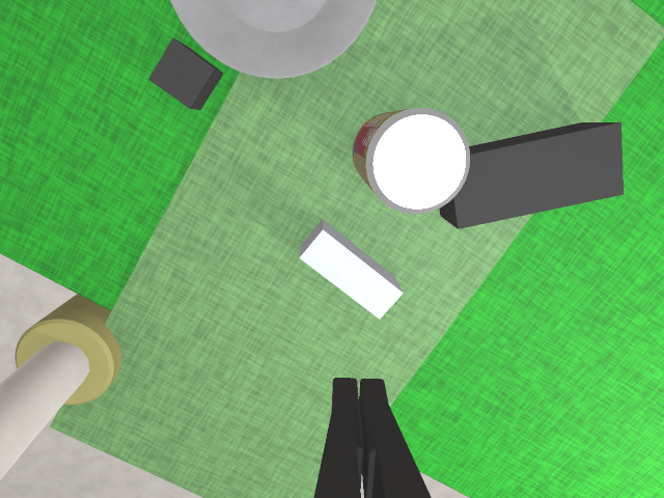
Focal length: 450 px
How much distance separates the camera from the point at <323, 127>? Approximately 39.1 centimeters
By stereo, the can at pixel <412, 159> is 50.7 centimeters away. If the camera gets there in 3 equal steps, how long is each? 16.9 centimeters
